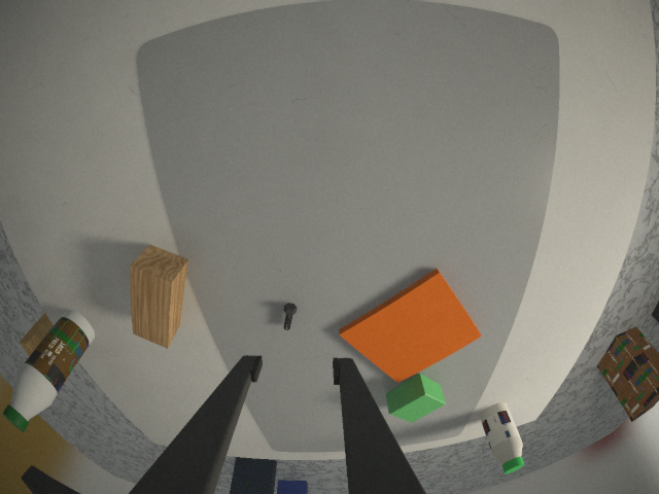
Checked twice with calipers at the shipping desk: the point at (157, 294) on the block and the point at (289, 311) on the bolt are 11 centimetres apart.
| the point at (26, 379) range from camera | 17 centimetres |
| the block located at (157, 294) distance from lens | 21 centimetres |
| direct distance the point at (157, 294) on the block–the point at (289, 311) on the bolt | 11 centimetres |
